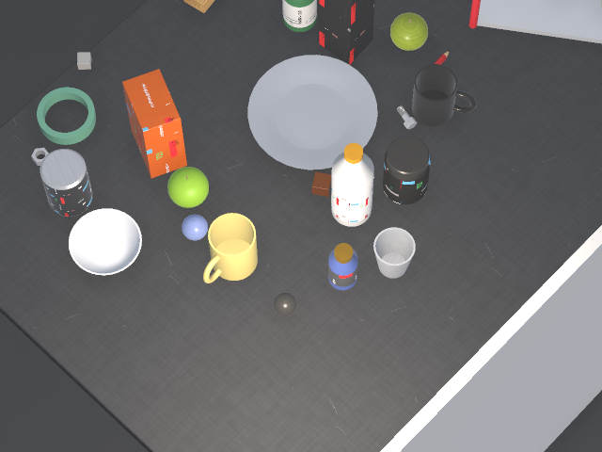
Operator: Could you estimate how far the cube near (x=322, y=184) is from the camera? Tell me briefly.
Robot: Somewhere near 3.18 metres.
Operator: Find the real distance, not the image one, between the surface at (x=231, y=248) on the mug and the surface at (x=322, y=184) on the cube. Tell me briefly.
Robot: About 0.18 metres.
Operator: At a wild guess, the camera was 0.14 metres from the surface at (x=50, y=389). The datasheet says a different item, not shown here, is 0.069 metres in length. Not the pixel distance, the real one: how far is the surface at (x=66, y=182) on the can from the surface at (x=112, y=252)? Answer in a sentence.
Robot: My estimate is 0.15 metres.
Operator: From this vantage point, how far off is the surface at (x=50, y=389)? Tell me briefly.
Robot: 3.94 metres.
